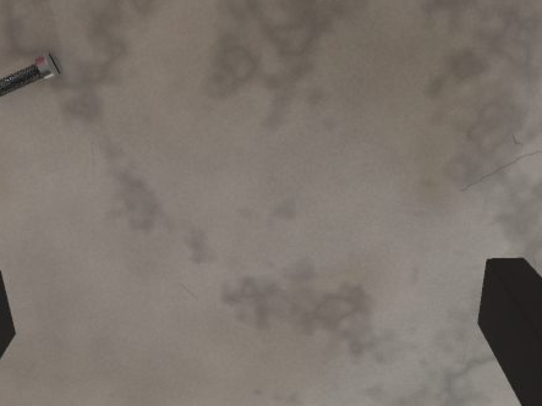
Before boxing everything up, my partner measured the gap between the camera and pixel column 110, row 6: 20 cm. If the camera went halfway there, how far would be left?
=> 10 cm
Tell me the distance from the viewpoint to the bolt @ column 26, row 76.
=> about 20.2 cm
